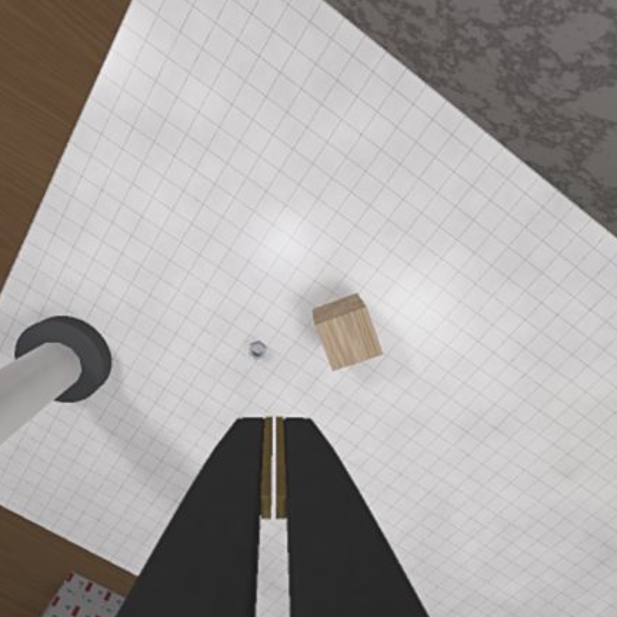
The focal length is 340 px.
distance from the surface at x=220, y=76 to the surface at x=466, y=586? 62.1 cm.
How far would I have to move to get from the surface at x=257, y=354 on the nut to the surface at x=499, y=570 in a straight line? 40.1 cm.
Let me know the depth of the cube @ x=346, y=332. 29.2 cm.
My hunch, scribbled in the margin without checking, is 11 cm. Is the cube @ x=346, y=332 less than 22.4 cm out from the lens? No.
